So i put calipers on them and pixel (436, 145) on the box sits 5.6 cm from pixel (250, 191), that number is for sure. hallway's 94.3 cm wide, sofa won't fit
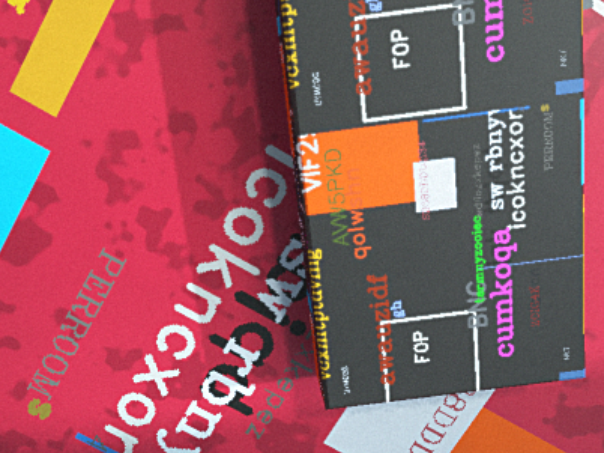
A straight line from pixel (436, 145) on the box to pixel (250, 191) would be 5.6 cm long.
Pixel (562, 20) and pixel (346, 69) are 5.3 cm apart.
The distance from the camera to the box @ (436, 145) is 18.7 cm.
